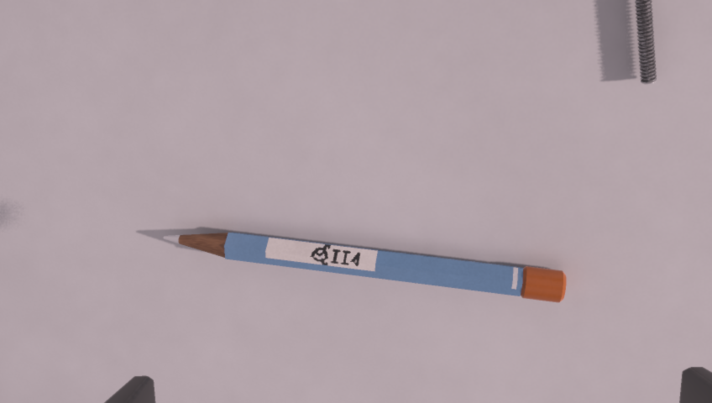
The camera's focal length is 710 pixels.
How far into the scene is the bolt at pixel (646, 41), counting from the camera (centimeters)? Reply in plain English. About 17.4 cm.
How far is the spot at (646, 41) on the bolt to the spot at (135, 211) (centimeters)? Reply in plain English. That's roughly 16.1 cm.
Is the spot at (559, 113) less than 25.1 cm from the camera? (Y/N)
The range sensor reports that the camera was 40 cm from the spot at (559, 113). N.
